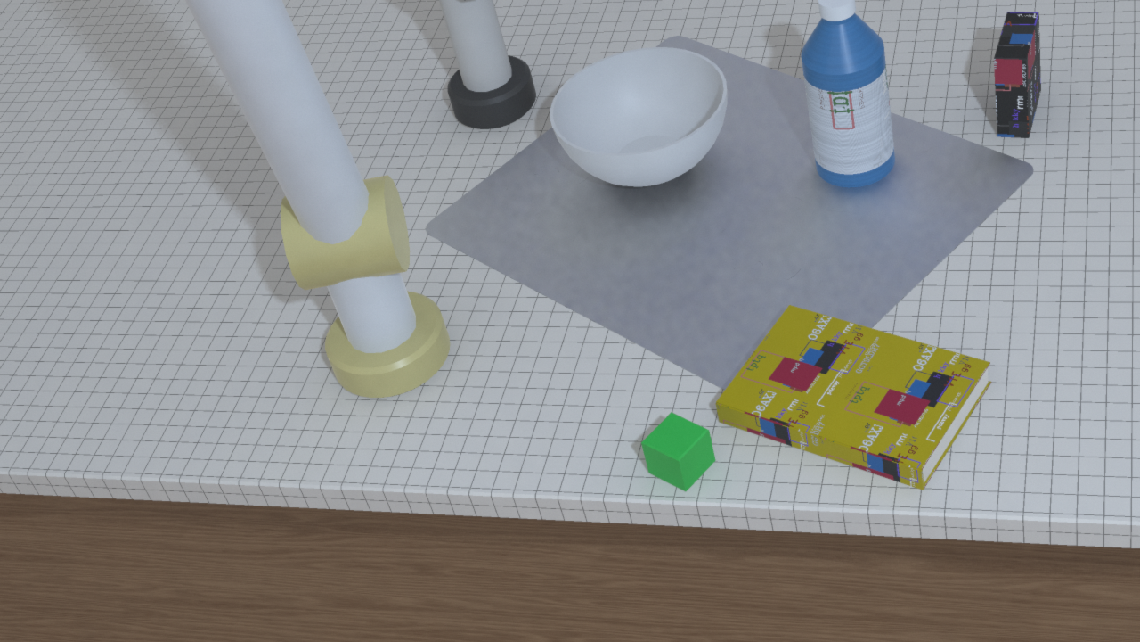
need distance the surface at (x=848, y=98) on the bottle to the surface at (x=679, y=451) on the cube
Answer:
~0.37 meters.
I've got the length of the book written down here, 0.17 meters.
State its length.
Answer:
0.17 meters.
